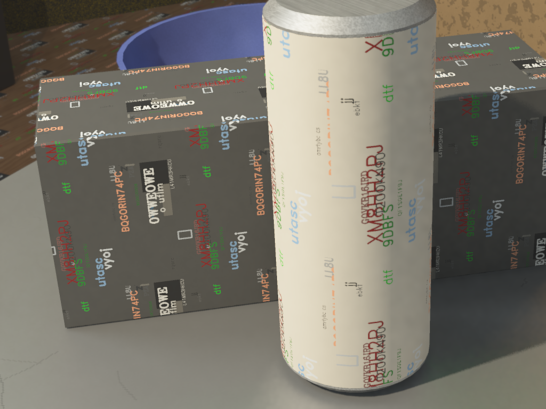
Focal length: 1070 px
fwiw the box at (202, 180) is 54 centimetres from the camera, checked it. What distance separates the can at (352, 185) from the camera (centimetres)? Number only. 45
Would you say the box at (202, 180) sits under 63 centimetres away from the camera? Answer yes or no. yes
